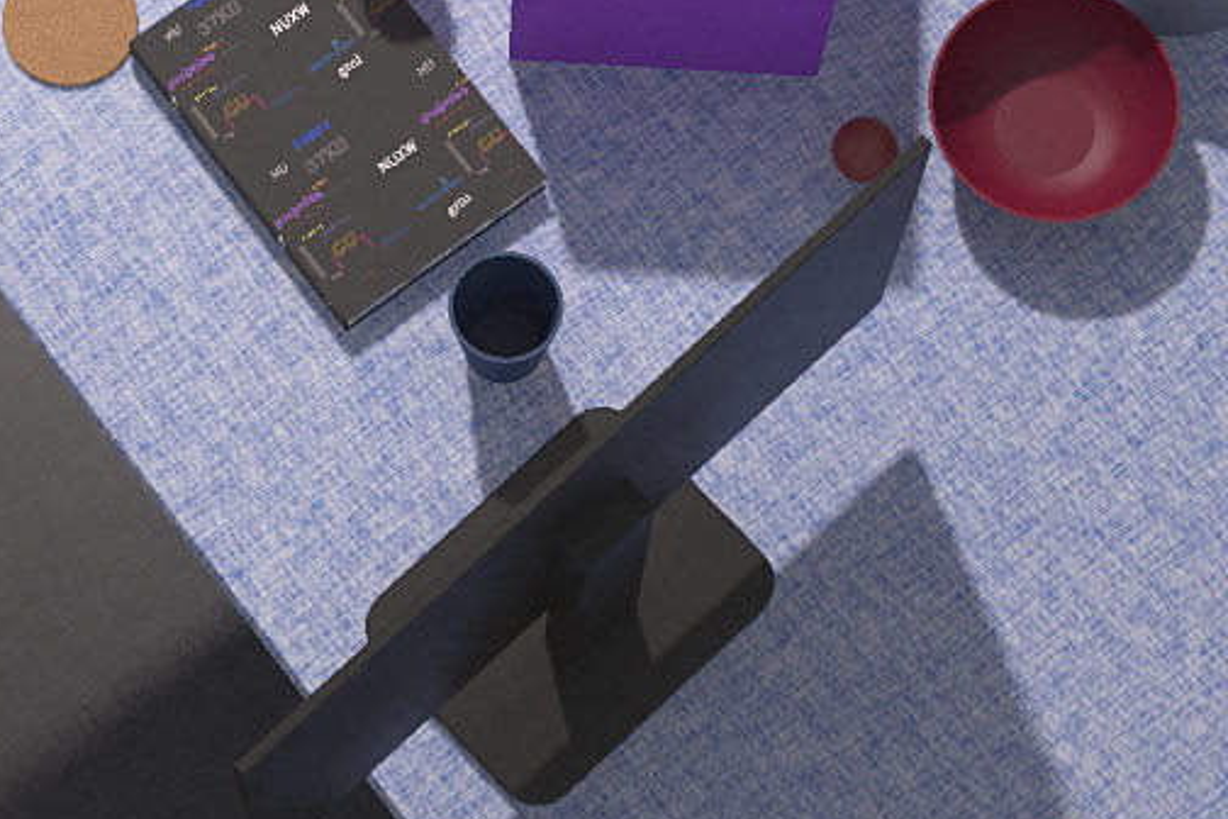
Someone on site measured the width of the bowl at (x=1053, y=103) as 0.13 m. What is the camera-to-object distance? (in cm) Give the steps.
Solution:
True size = 13.0 cm, as given
Edge pixels: (966, 15), (1142, 191)
Size in the image = √((1142 − 966)² + (191 − 15)²) = 249 px
Focal length ≈ 4670 px
Distance from the camera = focal length × true size ÷ size in the image = 4670 × 13.0 ÷ 249 = 243.8 cm
